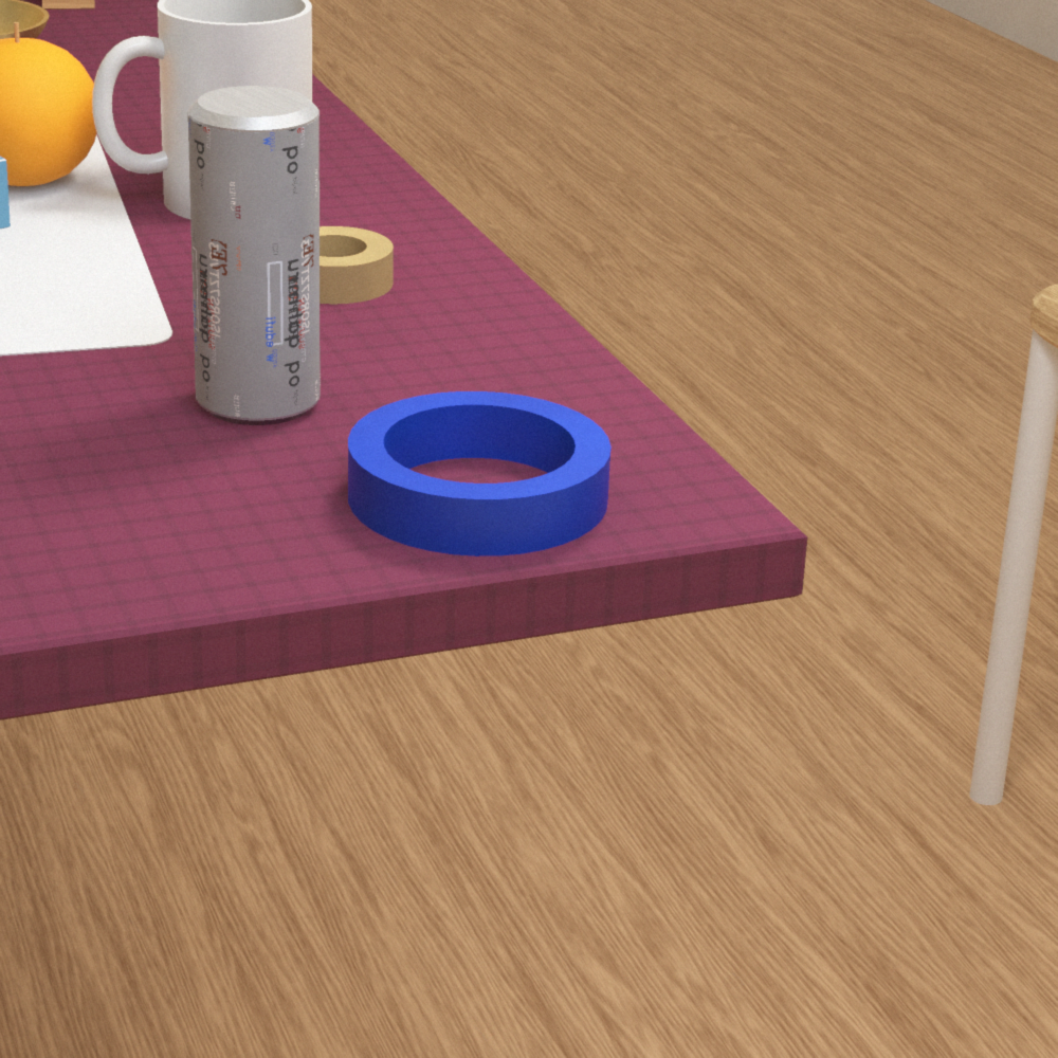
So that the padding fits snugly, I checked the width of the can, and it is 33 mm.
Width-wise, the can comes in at 33 mm.
